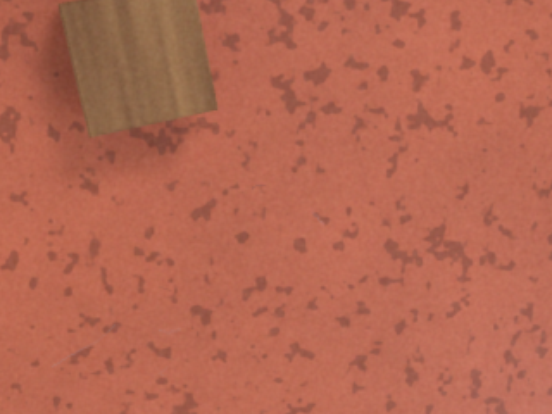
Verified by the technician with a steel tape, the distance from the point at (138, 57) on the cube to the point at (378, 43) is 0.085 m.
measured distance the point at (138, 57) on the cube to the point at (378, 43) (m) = 0.085
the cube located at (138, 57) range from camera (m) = 0.238
